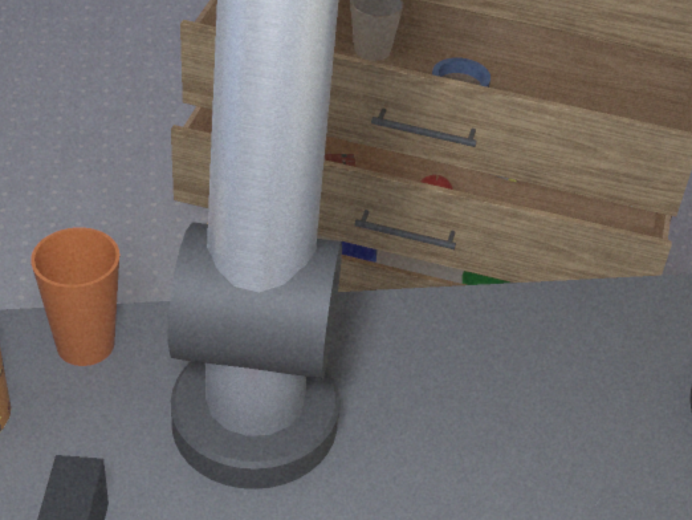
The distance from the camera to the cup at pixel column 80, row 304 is 40.3 in.
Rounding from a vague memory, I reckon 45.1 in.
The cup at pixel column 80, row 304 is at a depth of 40.3 in.
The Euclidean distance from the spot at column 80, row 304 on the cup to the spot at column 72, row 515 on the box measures 7.4 in.
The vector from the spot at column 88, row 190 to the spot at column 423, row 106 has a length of 37.6 in.
